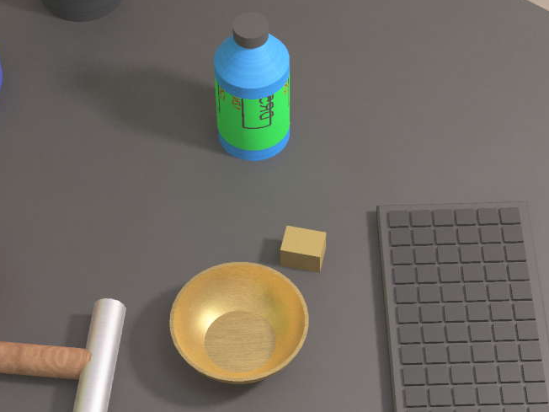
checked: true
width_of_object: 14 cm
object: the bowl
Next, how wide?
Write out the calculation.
Actual size = 14.0 cm (your figure)
No estimate is needed, so the answer is 14.0 cm.
